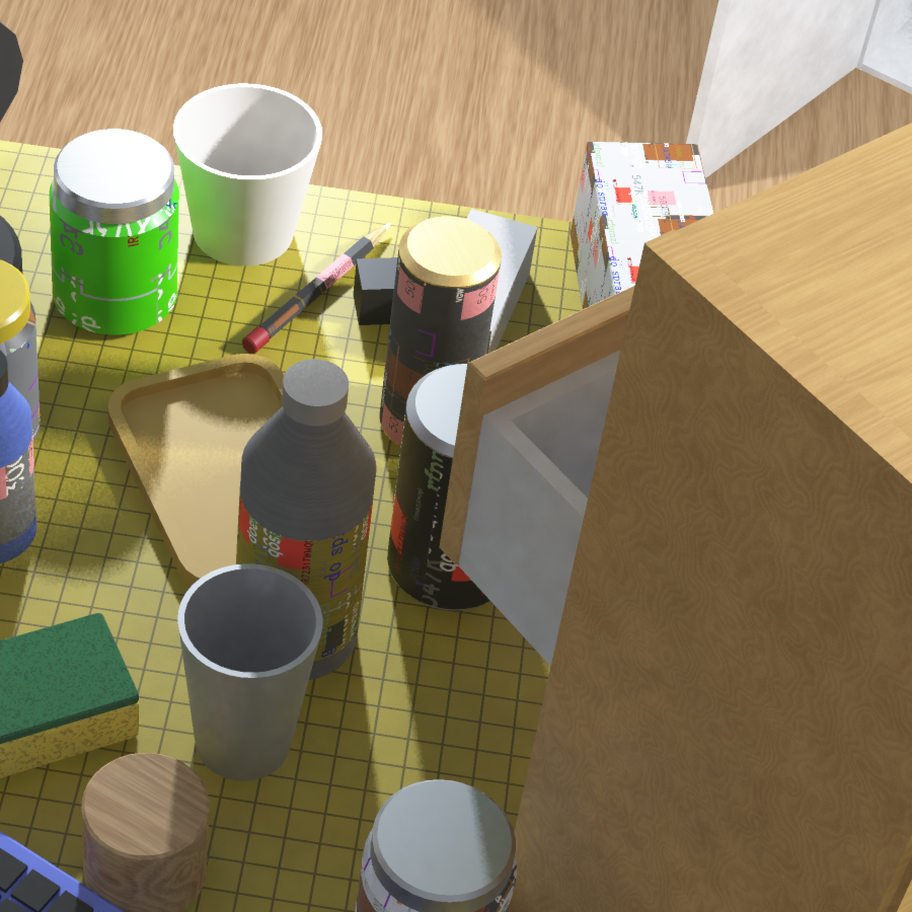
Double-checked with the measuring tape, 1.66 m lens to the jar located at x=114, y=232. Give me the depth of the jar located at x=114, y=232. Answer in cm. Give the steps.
Distance from the camera = 166.0 cm (given)
Answer: 166.0 cm
